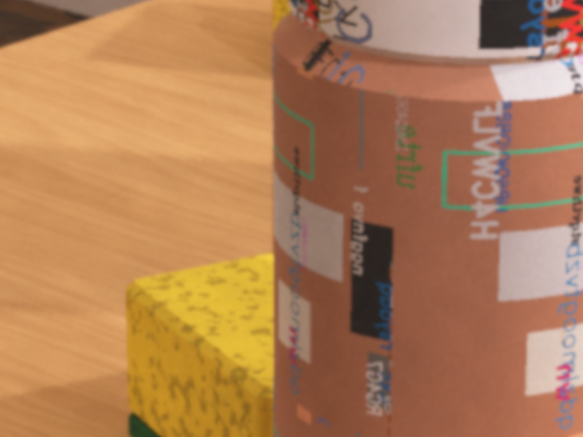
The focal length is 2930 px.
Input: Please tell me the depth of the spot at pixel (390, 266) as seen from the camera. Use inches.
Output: 20.6 inches.
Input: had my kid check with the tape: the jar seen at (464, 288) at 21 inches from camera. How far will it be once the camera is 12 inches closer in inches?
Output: 9 inches.
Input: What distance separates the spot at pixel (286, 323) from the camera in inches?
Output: 22.1 inches.
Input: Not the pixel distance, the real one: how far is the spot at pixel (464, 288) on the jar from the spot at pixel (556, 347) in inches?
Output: 0.9 inches.
